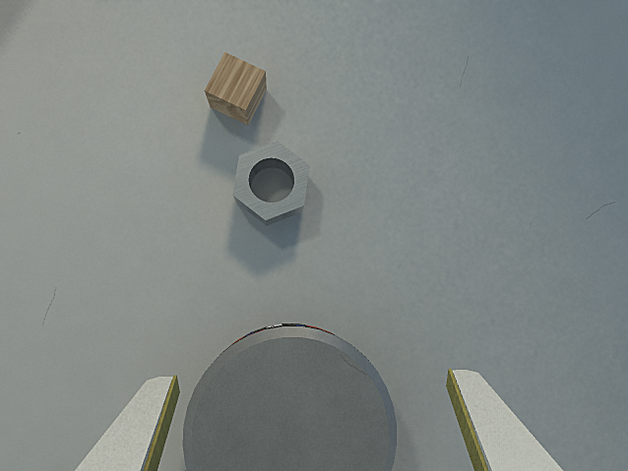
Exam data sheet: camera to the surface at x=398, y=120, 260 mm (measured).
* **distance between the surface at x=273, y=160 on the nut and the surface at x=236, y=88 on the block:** 36 mm
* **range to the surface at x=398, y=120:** 260 mm
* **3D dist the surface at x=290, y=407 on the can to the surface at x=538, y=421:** 124 mm
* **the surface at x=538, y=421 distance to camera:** 246 mm
